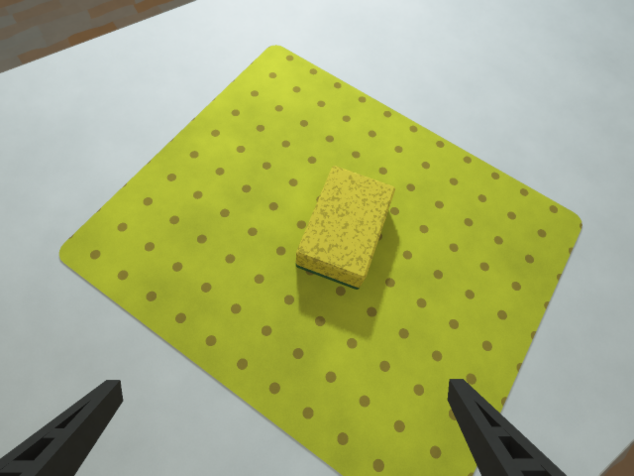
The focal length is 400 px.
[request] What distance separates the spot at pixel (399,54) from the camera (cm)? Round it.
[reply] 45
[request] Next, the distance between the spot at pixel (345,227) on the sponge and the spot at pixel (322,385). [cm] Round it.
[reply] 12
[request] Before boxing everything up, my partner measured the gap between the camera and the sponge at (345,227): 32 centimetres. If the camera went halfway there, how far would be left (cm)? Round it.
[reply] 16
